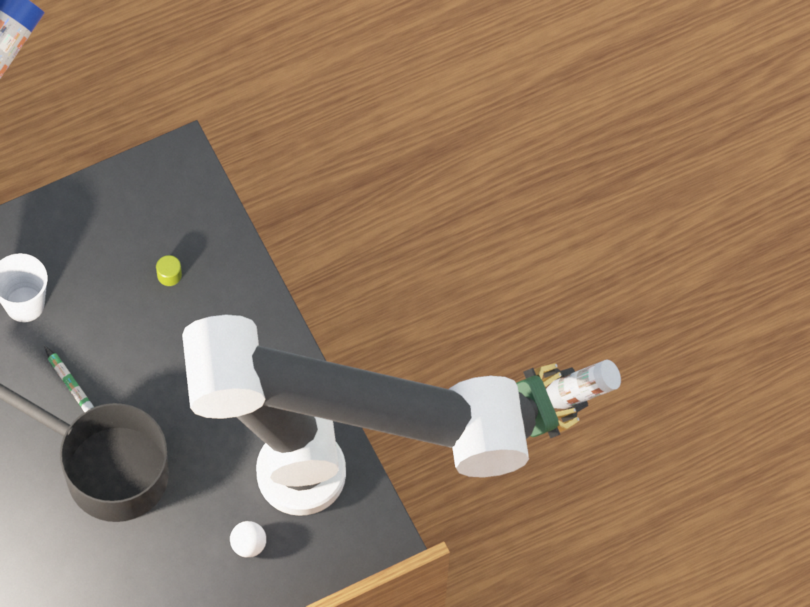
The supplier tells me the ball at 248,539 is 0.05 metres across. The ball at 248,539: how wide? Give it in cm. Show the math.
True size = 5.0 cm (as stated)
So the width is 5.0 cm.
